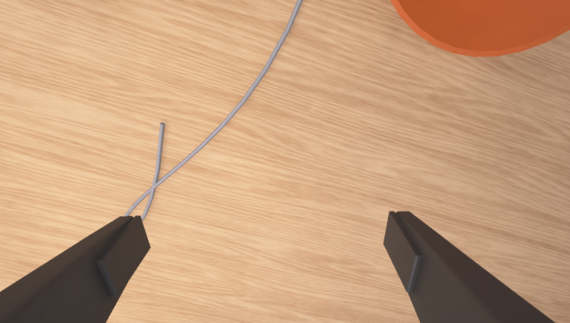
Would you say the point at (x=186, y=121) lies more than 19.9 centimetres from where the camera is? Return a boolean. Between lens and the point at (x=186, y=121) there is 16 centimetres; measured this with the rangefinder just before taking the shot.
false

